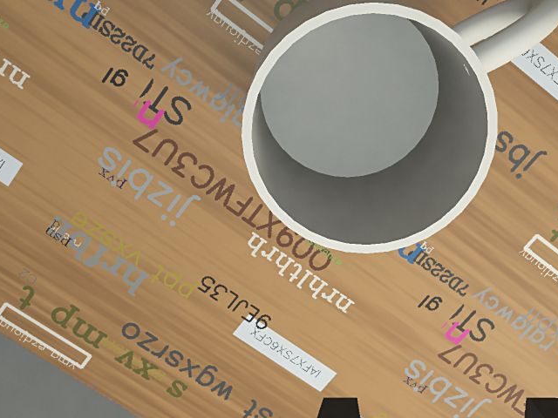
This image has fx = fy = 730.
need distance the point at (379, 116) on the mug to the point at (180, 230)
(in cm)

10 cm

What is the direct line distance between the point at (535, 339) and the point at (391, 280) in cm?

7.5 cm

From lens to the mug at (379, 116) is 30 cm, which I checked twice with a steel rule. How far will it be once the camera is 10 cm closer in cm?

20 cm

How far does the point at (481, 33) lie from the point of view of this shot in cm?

26.8 cm

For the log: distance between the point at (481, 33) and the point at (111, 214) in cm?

17 cm

